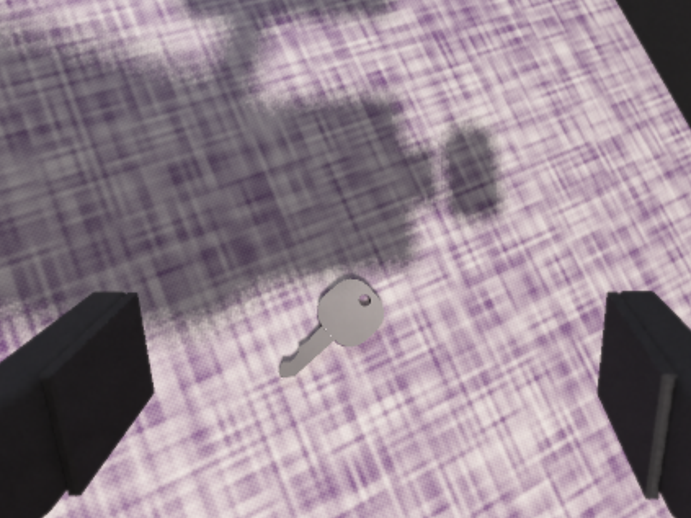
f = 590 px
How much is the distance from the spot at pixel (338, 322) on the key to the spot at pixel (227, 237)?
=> 46 mm.
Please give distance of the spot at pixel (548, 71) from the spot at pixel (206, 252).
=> 152 mm.
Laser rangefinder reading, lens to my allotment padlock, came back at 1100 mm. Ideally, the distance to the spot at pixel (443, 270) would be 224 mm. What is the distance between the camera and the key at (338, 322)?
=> 192 mm.
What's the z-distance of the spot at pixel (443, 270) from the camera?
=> 204 mm.
